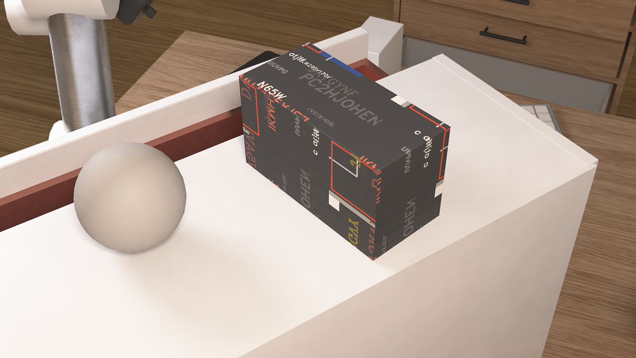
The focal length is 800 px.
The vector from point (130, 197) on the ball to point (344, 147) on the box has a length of 13 centimeters.
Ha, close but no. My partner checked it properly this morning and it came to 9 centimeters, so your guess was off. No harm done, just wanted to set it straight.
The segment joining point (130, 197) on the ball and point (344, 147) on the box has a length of 9 centimeters.
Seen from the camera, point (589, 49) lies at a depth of 145 centimeters.
